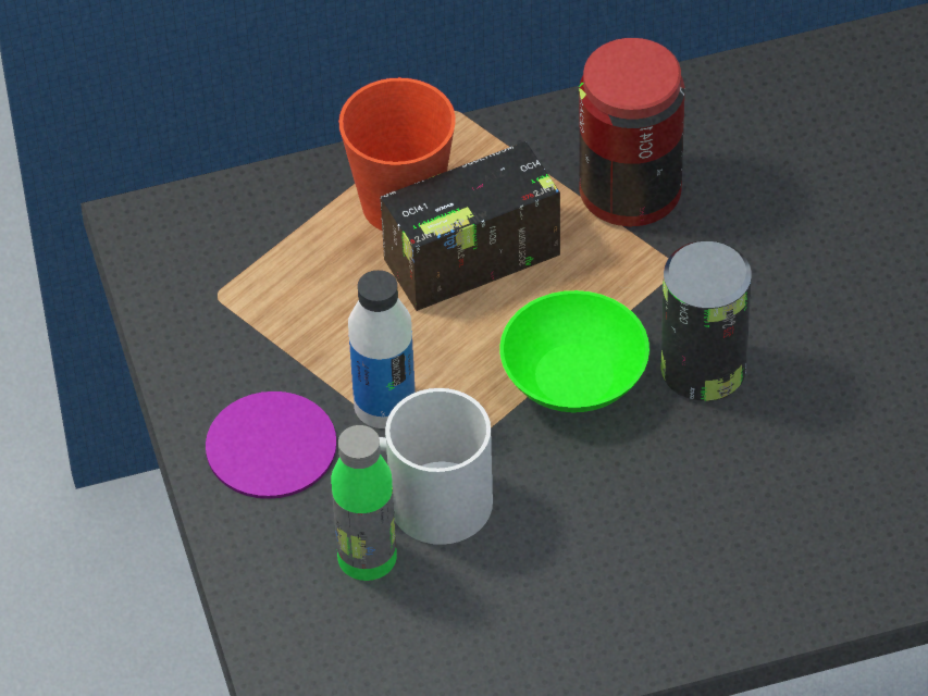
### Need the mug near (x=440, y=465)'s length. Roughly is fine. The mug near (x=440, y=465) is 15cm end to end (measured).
15cm, going by the figure you gave.

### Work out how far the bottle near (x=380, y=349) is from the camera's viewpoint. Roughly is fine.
Depth: 376cm.

